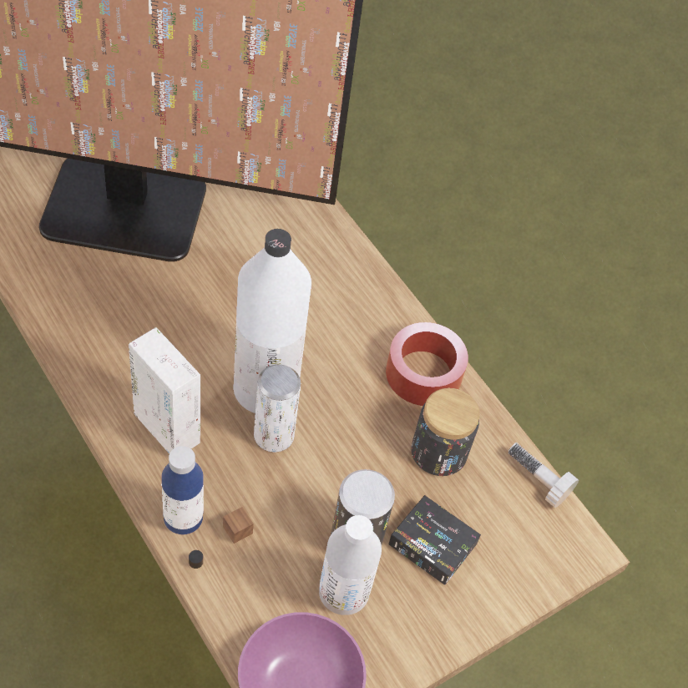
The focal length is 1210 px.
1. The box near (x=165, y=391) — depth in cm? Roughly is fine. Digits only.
144
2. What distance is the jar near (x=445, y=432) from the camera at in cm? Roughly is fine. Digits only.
150
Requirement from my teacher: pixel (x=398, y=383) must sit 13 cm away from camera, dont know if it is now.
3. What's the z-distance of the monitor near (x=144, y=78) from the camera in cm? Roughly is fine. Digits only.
157
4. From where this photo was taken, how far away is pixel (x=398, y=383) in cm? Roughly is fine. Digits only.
163
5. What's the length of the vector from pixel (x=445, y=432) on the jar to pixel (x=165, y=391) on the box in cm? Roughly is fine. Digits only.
35
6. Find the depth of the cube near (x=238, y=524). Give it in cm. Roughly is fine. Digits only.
148
